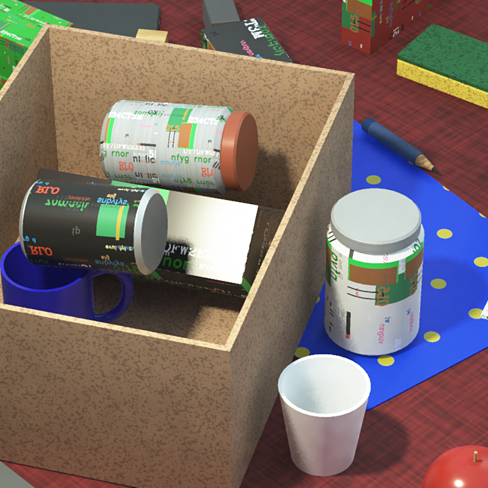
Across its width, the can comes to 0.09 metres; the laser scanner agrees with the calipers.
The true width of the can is 0.09 metres.
